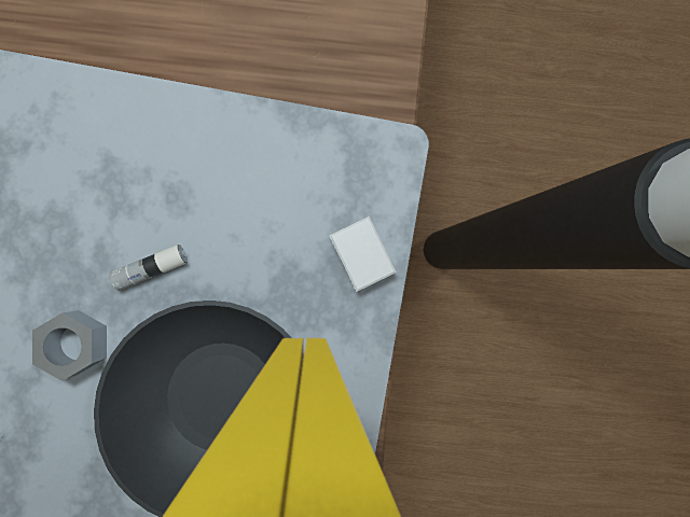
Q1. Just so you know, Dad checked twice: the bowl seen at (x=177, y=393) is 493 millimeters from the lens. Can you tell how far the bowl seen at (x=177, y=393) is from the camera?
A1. 493 millimeters

